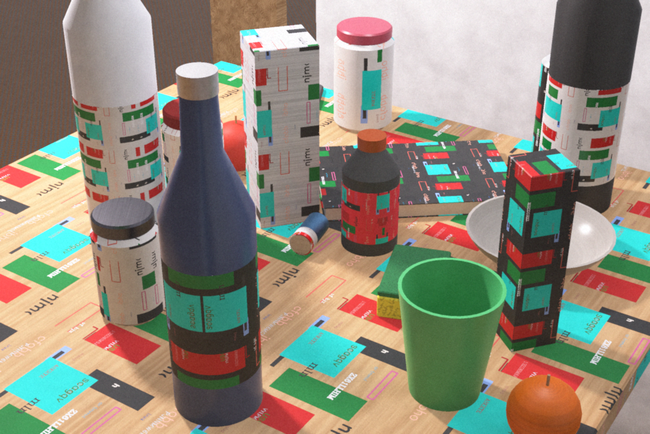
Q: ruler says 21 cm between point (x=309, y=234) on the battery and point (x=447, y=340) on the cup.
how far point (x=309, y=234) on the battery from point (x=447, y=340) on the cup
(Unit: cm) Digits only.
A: 21
